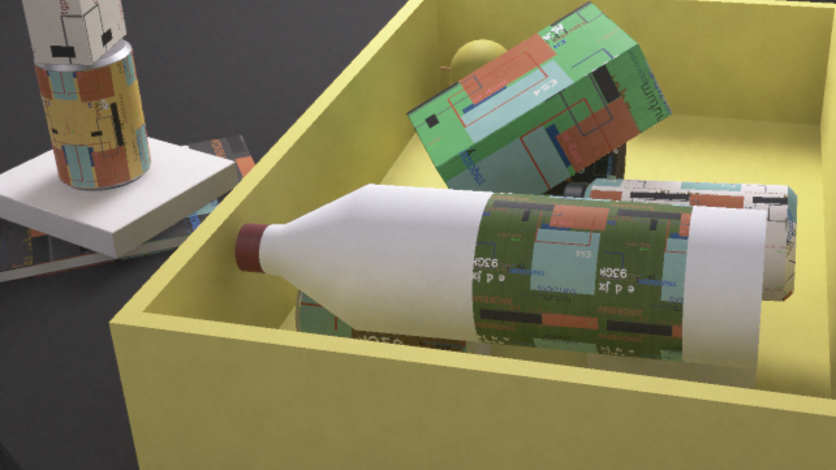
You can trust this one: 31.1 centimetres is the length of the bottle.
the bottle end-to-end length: 31.1 centimetres
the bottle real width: 8.5 centimetres
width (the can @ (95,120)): 7.2 centimetres
